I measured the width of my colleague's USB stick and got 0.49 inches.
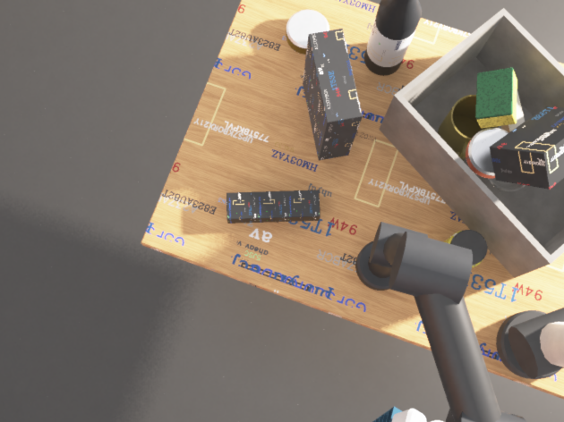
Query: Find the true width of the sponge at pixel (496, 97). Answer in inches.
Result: about 2.5 inches
